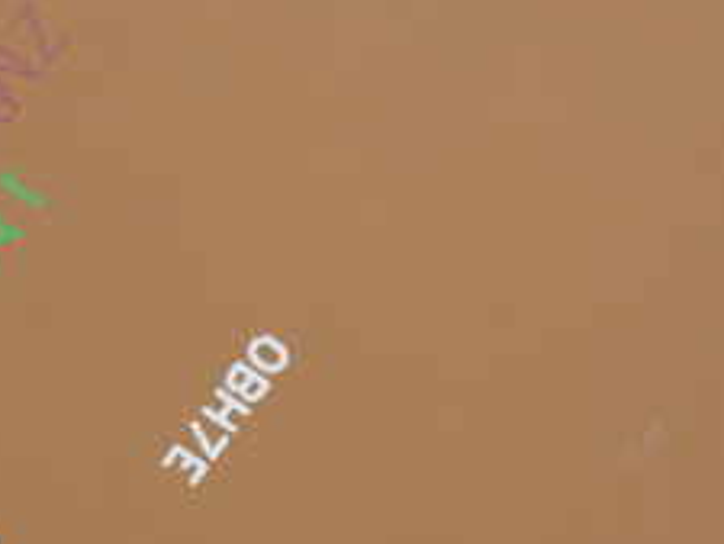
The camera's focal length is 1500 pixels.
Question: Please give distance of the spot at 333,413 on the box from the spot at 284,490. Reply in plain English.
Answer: Roughly 0.9 centimetres in a straight line.

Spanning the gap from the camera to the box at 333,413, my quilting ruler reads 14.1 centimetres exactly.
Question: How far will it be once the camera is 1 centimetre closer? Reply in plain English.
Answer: It works out to 13.1 centimetres.

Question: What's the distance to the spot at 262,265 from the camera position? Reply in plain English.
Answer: It's 13.8 centimetres away.

